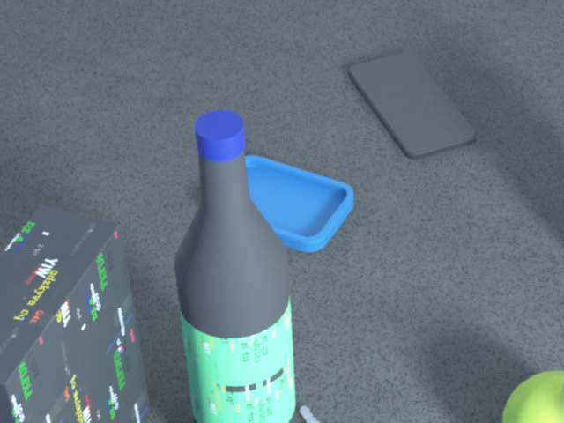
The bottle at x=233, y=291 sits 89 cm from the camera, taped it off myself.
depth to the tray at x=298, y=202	124 cm
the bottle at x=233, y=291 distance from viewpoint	89 cm
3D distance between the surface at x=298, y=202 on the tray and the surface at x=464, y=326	20 cm
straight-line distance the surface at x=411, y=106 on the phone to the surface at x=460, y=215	15 cm
